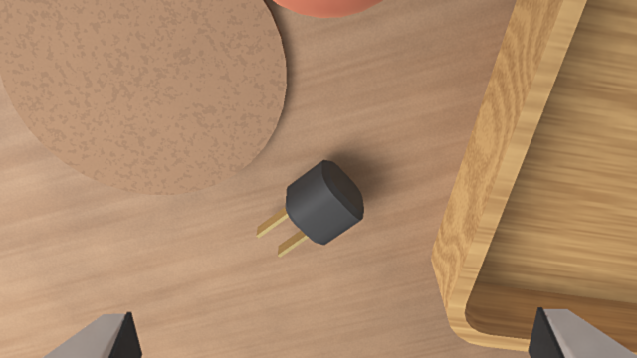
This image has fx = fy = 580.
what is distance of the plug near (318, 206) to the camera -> 21.4 cm
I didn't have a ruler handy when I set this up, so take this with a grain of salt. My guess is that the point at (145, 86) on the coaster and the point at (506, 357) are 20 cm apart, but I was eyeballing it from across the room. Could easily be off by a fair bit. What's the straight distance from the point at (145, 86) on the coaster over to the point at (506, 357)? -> 21.4 cm
